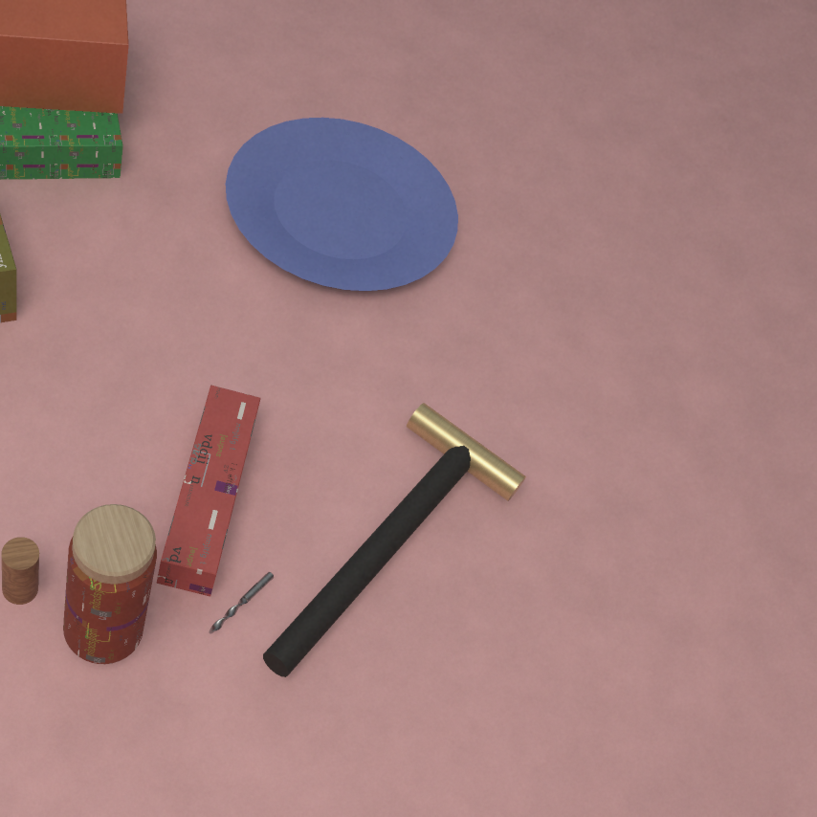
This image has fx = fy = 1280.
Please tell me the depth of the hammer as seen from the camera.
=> About 1042 mm
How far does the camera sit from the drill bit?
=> About 1003 mm
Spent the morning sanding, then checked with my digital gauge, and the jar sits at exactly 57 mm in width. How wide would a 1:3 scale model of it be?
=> 19 mm
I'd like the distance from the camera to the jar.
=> About 849 mm
